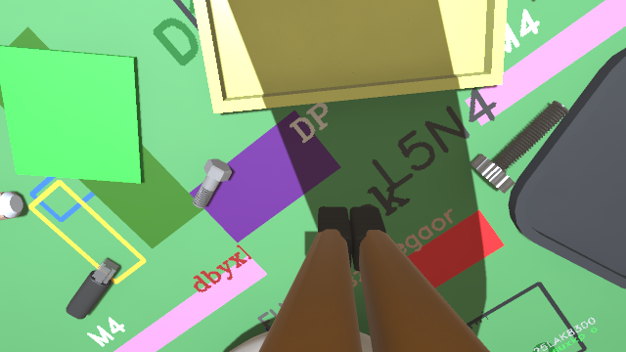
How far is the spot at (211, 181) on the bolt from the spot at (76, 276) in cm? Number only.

14

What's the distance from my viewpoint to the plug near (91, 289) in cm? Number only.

31.2

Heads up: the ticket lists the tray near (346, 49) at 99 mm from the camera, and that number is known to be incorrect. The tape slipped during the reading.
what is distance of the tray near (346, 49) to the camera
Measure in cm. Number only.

26.3

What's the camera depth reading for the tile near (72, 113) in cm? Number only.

27.2

